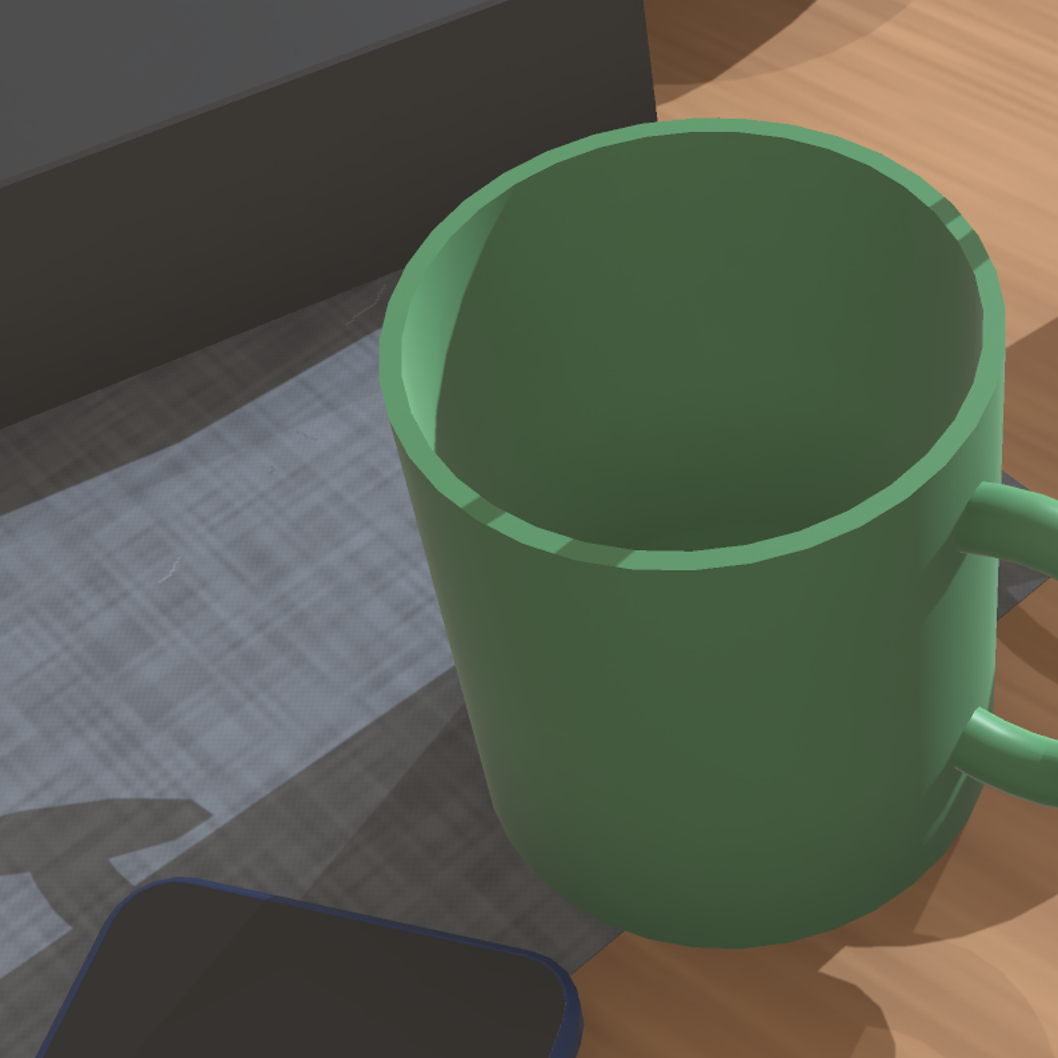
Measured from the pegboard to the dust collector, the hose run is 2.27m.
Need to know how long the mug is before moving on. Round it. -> 0.12m
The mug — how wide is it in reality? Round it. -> 0.08m
